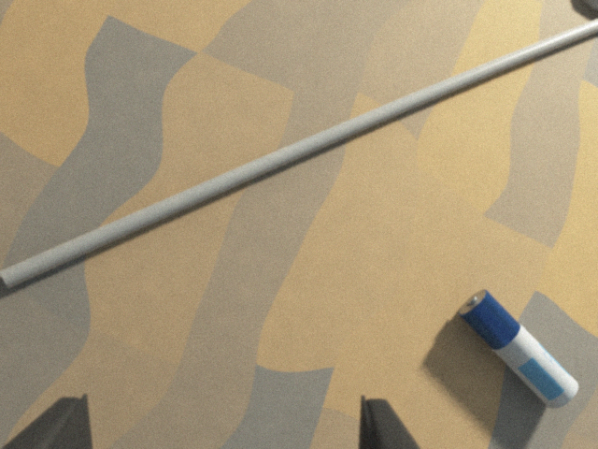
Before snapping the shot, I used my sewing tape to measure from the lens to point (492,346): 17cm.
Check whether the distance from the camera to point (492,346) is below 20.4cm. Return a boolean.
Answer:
true
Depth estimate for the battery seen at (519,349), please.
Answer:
The distance from the camera to the battery seen at (519,349) is 16.7cm.
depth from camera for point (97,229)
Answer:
The distance between the lens and point (97,229) is 15cm.
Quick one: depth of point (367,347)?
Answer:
The scene depth at point (367,347) is 16.5cm.
